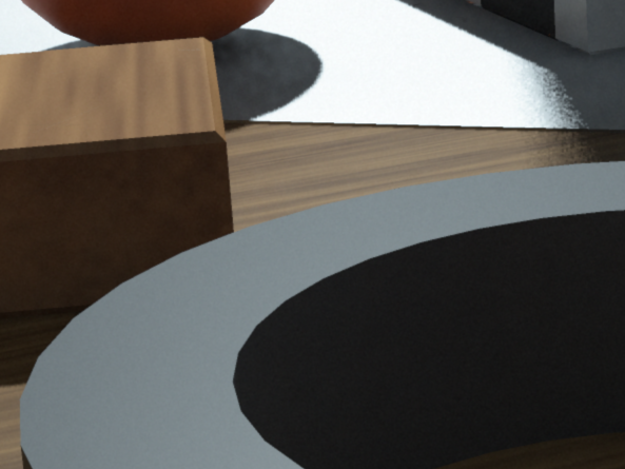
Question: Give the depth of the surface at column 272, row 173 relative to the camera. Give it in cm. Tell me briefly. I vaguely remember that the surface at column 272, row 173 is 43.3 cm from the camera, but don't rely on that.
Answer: The surface at column 272, row 173 sits about 32.5 cm away.

